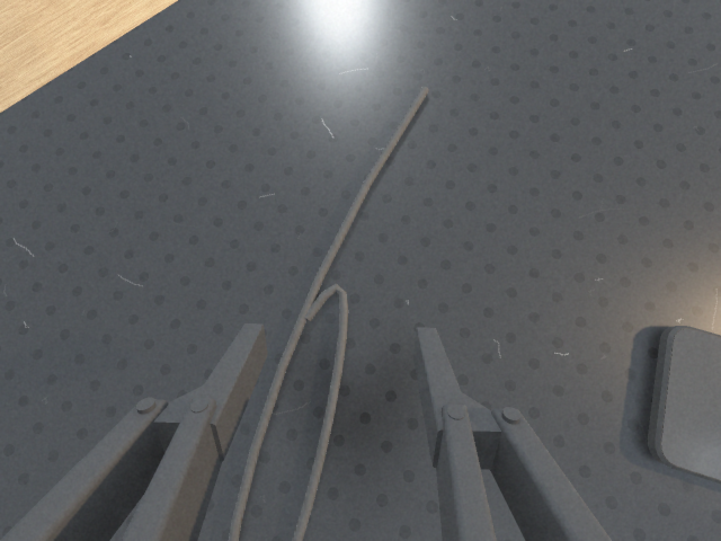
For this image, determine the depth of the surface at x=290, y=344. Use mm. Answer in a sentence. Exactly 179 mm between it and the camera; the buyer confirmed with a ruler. The depth is 179 mm.
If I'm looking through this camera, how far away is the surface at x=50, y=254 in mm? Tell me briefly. Depth: 199 mm.
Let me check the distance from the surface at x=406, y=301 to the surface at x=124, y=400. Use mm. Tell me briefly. Straight line: 159 mm.
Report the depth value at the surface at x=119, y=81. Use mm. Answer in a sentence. That's 223 mm.
